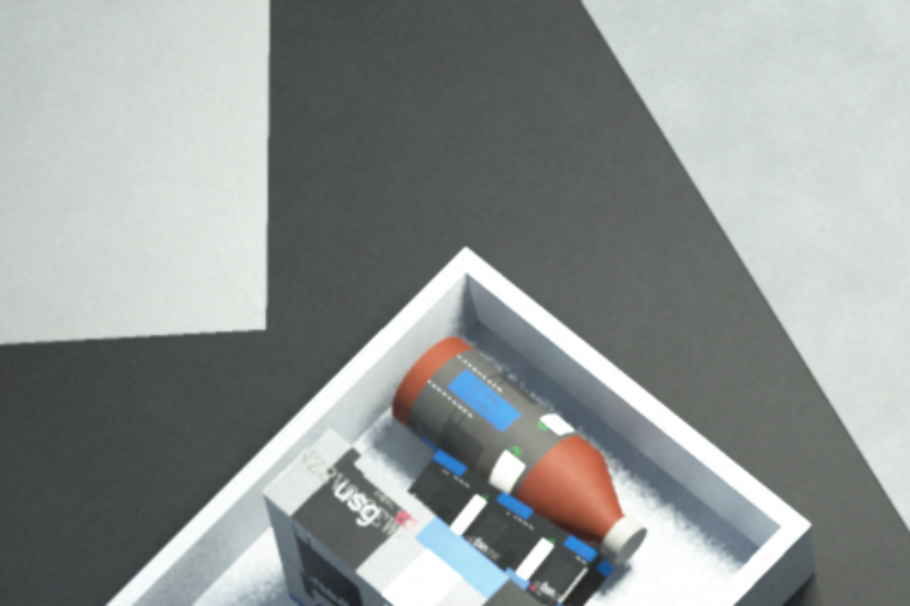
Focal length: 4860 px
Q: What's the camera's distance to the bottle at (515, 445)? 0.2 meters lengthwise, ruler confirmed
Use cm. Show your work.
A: True size = 20.0 cm (given)
Opposite edges: (412, 366), (637, 547)
Apparent size = √((637 - 412)² + (547 - 366)²) = 289 px
Distance = focal length × true size / apparent size = 4860 × 20.0 / 289 = 336.3 cm
